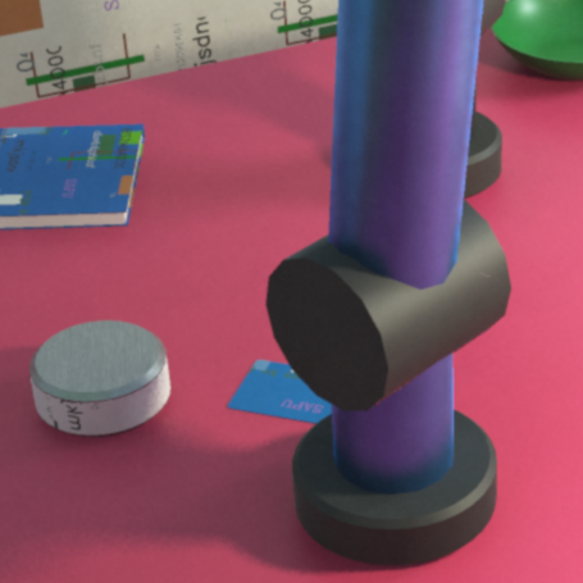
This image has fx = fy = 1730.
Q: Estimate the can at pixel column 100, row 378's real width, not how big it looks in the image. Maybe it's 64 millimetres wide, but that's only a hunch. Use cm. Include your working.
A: Depth ~ 107.6 cm
Edges: (33, 389), (166, 367)
Apparent size = sqrt((166 - 33)**2 + (389 - 367)**2) = 135 px
Physical size = depth * apparent size / focal length = 107.6 * 135 / 1730 = 8.4 cm
